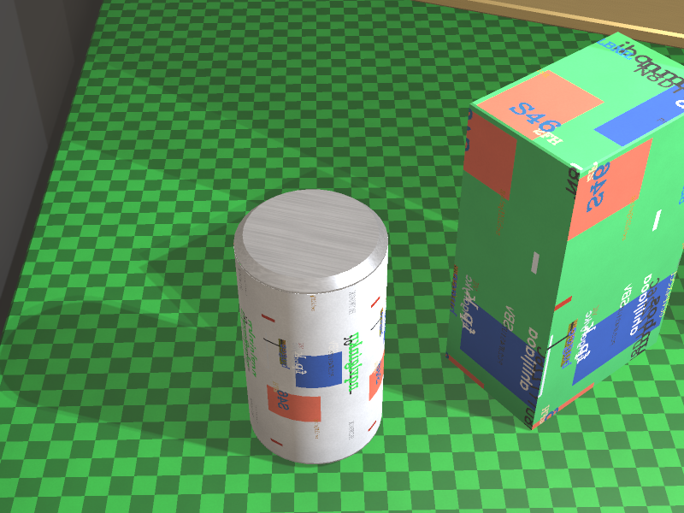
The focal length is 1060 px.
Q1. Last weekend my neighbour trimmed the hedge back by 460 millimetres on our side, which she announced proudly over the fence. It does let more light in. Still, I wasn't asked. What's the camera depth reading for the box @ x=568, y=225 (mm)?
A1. Looks like 435 millimetres.

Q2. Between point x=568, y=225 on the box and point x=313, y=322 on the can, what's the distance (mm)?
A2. About 112 millimetres apart.

